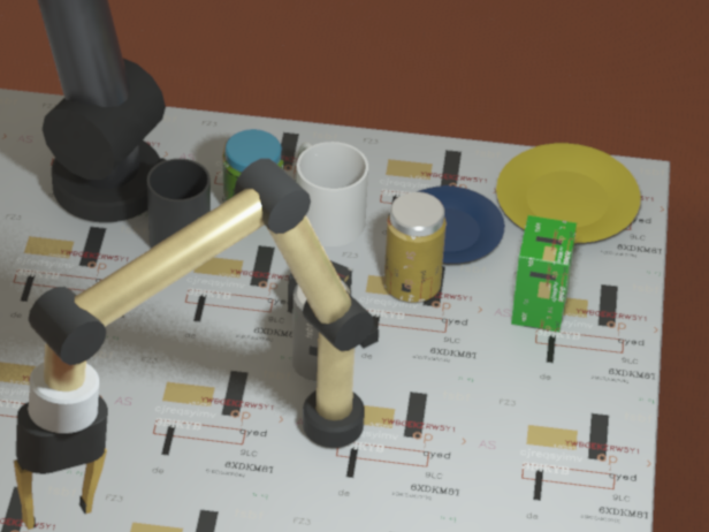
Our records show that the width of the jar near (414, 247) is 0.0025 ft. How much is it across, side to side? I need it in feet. I think there's been a mix-up: it looks like 0.2 ft, not 0.0025 ft.
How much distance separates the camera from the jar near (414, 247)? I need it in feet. 9.5 ft
